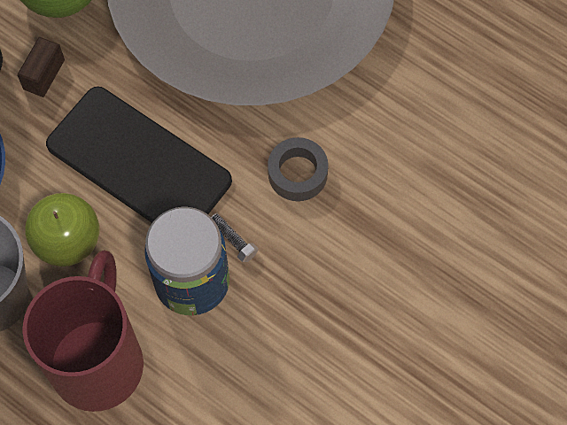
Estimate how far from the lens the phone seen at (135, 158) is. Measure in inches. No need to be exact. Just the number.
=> 43
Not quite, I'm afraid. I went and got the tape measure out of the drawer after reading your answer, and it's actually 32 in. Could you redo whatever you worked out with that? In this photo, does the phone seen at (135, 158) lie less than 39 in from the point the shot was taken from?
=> Yes.
